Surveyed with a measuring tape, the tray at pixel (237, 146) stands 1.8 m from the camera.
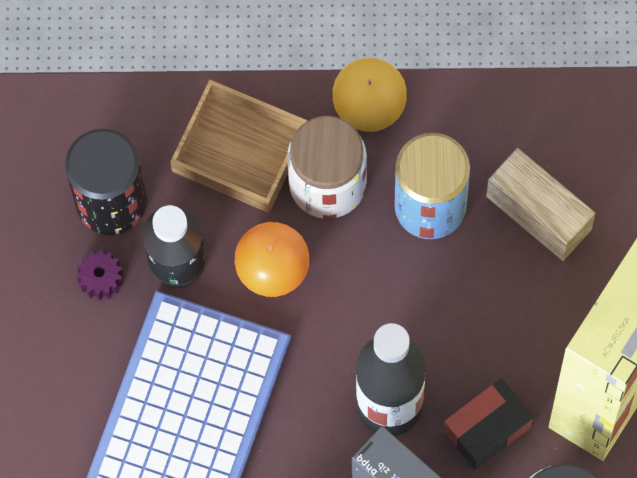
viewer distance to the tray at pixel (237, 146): 1.8 m
